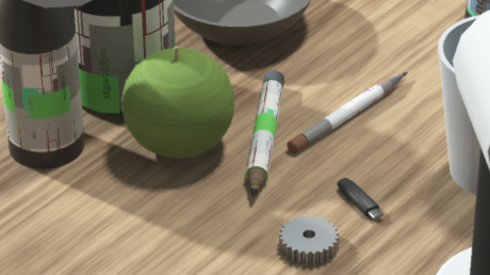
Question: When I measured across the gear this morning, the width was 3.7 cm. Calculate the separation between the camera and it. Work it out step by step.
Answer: Actual span ≈ 3.7 cm (as stated)
Edges: (279, 240), (338, 240)
Apparent span = 338 − 279 = 59 px
Focal length ≈ 1750 px
Depth = focal length × actual span / apparent span = 1750 × 3.7 / 59 = 109.7 cm
